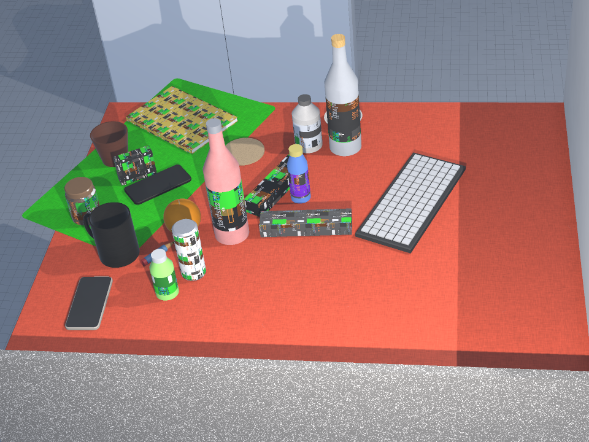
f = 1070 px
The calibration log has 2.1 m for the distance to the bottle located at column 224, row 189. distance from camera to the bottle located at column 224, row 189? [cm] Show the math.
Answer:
Distance from the camera ~ 210.0 cm (your figure)
So the depth is 210.0 cm.
